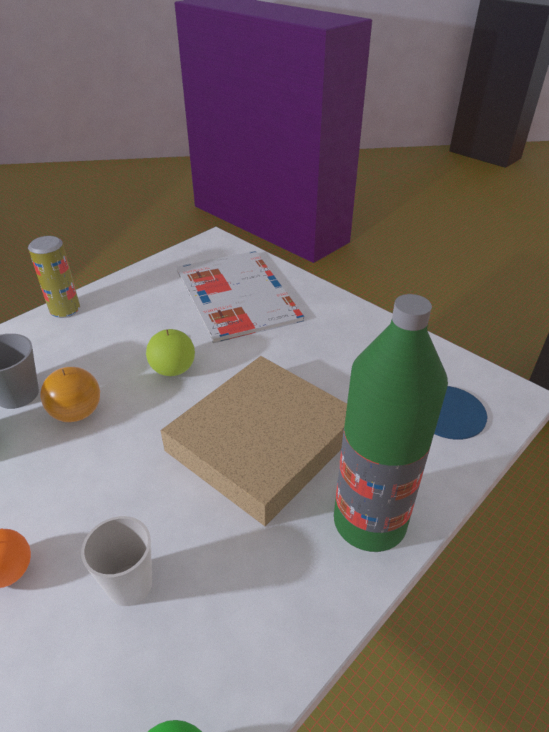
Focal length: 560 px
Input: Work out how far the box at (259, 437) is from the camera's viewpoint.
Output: 70.6 centimeters.
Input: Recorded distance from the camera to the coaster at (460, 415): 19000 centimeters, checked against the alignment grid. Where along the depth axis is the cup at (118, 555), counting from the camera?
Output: 60 centimeters.
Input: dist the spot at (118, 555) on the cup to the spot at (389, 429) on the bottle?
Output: 32.6 centimeters.
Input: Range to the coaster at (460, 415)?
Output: 19000 centimeters can't be right. It looks like about 78.7 centimeters.
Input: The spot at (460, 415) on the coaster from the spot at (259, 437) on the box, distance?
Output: 29.5 centimeters.
